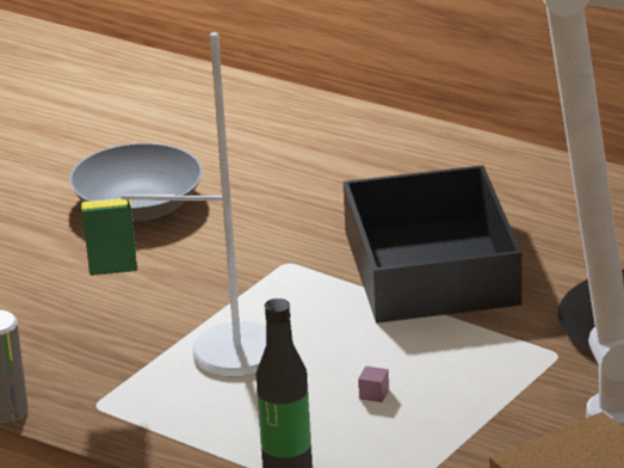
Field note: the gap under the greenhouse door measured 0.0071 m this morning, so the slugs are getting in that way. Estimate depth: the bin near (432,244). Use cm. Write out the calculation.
Physical size ≈ 21.3 cm
Edges: (352, 253), (512, 233)
Size in pixels = √((512 − 352)² + (253 − 233)²) = 161 px
Focal length ≈ 2680 px
Depth = focal length × physical size / size in pixels = 2680 × 21.3 / 161 = 354.6 cm
